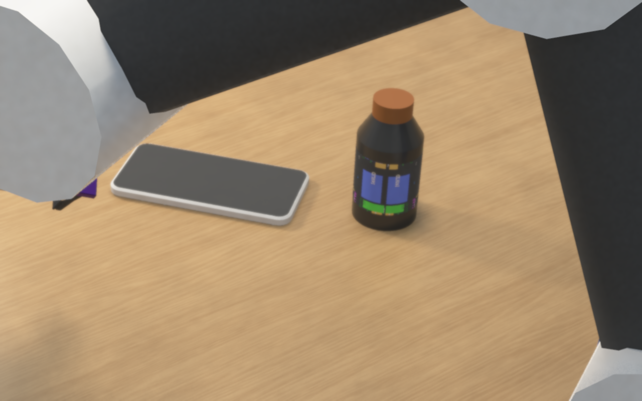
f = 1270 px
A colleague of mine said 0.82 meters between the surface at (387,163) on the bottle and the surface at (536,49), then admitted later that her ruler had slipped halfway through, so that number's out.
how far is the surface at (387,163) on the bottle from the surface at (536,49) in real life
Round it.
That's roughly 0.39 meters.

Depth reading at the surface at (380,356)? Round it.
The depth is 0.84 meters.

